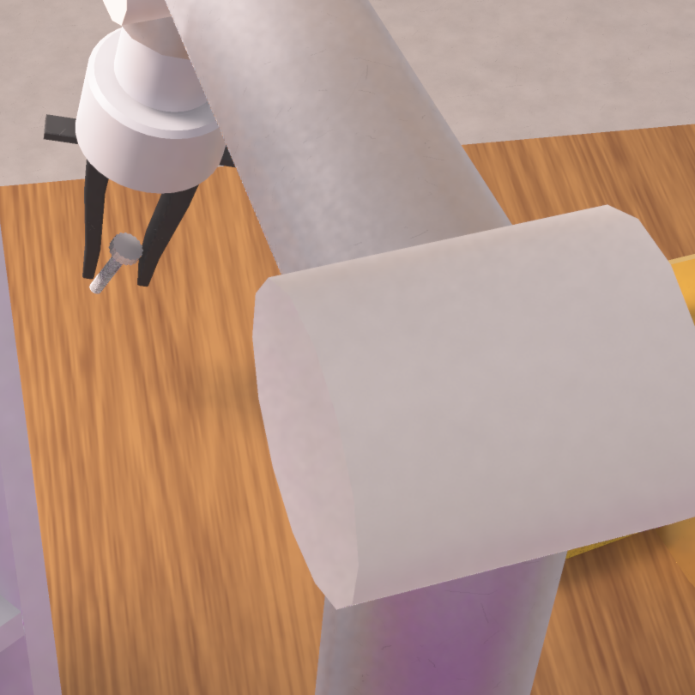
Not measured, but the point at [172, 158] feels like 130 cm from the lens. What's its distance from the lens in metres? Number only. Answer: 1.117
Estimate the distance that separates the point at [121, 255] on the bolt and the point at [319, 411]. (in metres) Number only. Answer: 0.647
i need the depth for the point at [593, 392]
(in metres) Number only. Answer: 0.602
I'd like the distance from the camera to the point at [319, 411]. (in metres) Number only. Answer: 0.602
